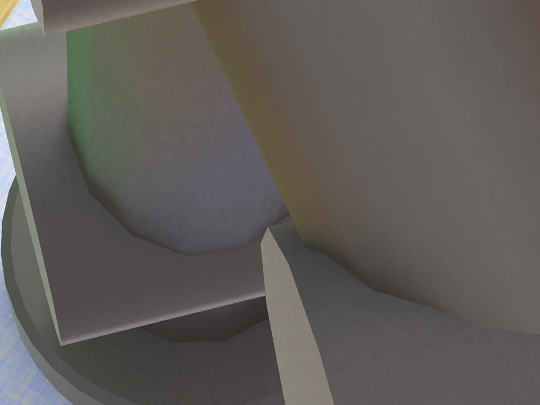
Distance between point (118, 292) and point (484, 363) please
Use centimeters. 45.9 cm
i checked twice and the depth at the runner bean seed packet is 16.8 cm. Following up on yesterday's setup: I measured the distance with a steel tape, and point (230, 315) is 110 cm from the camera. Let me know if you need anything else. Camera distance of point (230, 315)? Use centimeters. 110 cm
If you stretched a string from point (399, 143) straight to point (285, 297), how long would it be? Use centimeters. 6 cm
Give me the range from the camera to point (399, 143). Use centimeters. 57.2 cm
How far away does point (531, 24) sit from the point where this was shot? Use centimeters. 56.8 cm
